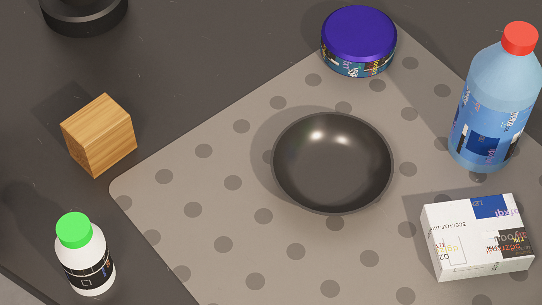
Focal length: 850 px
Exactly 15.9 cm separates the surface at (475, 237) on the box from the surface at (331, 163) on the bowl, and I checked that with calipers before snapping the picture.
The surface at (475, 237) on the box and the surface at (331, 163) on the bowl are 15.9 cm apart.
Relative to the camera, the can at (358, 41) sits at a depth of 88.9 cm.
